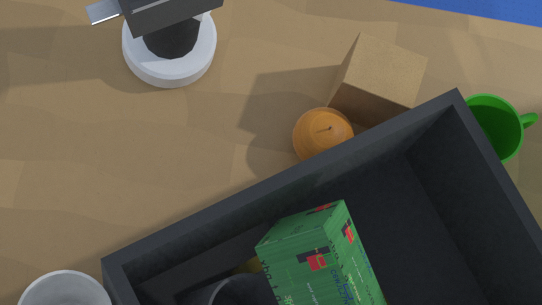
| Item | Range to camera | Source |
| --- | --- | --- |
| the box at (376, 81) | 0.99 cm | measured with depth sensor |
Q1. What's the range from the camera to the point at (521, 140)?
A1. approximately 1.01 m

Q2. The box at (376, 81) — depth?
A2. I think there's been a mix-up: it looks like 0.99 m, not 0.99 cm.

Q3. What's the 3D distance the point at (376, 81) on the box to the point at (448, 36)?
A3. approximately 0.18 m

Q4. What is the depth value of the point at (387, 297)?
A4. approximately 1.02 m

